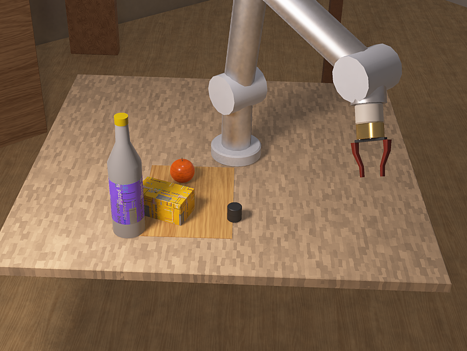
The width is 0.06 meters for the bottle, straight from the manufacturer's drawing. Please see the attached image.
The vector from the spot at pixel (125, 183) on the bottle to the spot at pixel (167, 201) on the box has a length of 0.11 meters.
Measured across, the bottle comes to 0.06 meters.
